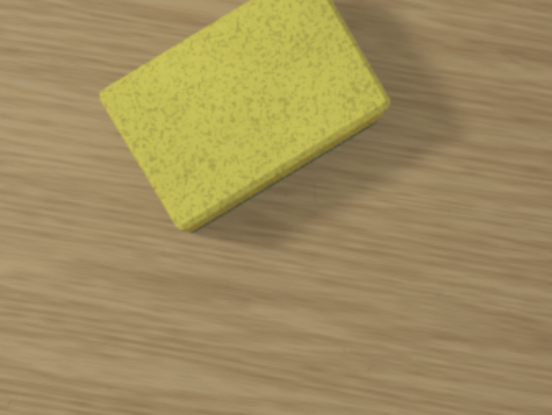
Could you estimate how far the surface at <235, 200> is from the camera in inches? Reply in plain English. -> About 9.5 inches.
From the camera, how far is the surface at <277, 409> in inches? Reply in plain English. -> Looks like 10.2 inches.
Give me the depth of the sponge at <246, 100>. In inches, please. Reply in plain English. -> The sponge at <246, 100> sits about 9.4 inches away.
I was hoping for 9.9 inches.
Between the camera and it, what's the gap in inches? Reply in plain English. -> It's 9.4 inches away.
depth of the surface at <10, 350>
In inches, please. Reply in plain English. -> Looks like 10.3 inches.
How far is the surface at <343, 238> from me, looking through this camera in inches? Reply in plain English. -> Around 10.4 inches.
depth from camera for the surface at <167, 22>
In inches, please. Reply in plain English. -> That's 10.6 inches.
